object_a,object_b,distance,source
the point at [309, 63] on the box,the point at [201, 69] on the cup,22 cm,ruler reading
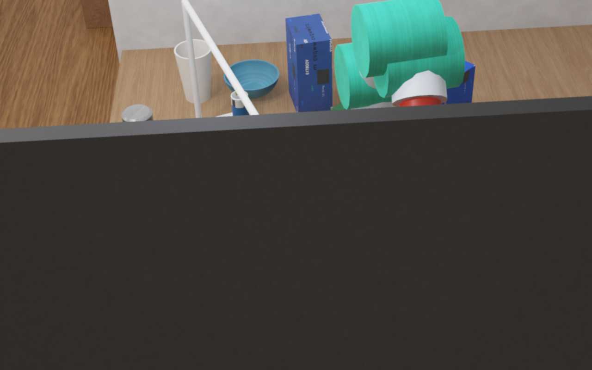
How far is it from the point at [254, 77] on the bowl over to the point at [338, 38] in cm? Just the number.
23.7
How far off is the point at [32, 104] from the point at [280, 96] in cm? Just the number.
187
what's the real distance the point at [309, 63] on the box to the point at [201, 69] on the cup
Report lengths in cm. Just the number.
22
